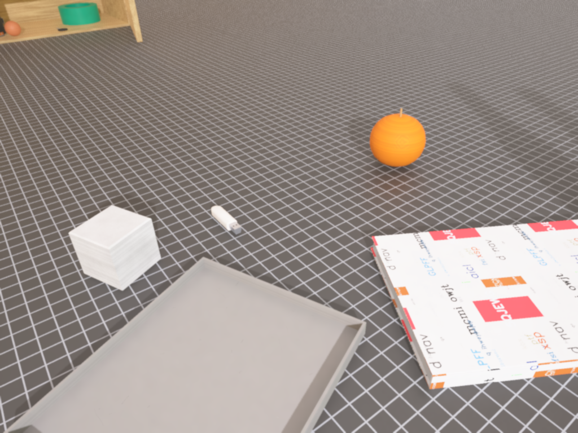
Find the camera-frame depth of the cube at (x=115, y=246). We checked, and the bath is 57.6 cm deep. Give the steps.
Real span ≈ 7.5 cm
Edges: (83, 269), (152, 225)
Span in pixels = √((152 - 83)² + (269 - 225)²) = 82 px
Focal length ≈ 430 px
Distance = focal length × real span / span in pixels = 430 × 7.5 / 82 = 39.3 cm
